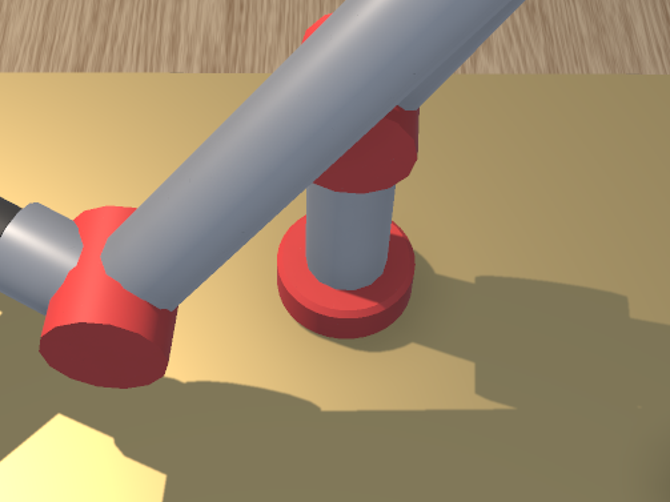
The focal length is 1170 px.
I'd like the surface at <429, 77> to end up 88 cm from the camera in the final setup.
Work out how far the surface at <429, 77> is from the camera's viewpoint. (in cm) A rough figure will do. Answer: Around 64 cm.
